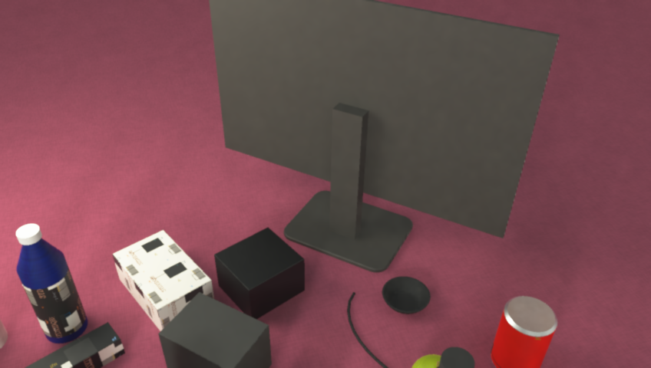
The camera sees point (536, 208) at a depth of 46 inches.
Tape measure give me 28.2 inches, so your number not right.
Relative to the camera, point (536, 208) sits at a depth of 28.2 inches.
